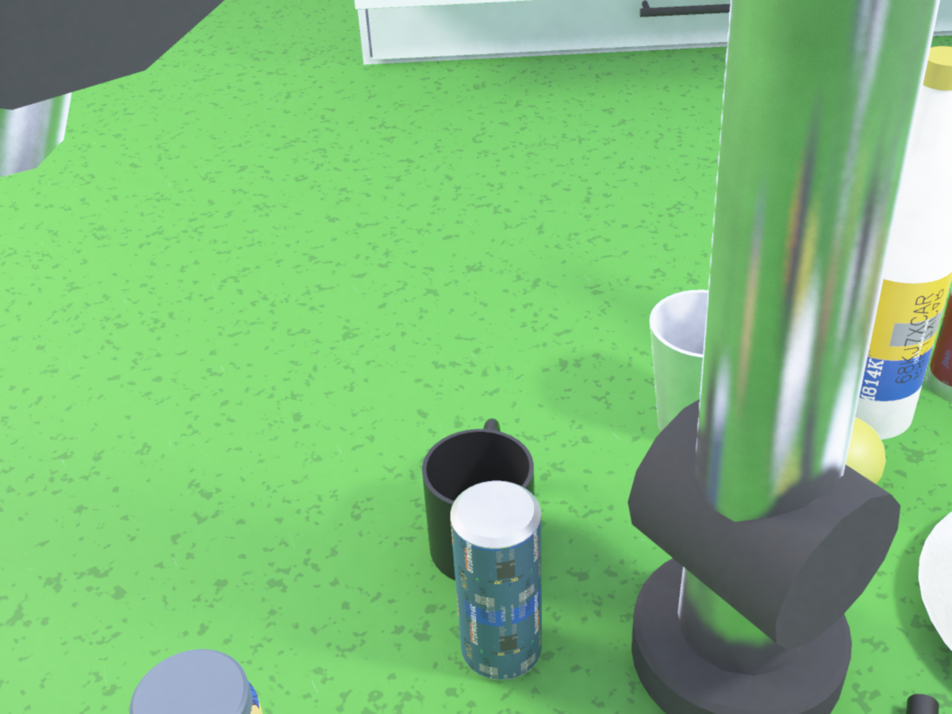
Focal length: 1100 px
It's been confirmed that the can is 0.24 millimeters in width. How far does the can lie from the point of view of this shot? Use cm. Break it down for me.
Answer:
0.24 millimeters can't be right, so I'll go by the picture.
Actual size ≈ 5.1 cm
Edges: (456, 581), (541, 579)
Apparent size = sqrt((541 - 456)^2 + (581 - 579)^2) = 85 px
Depth = focal length * actual size / apparent size = 1100 * 5.1 / 85 = 66.0 cm
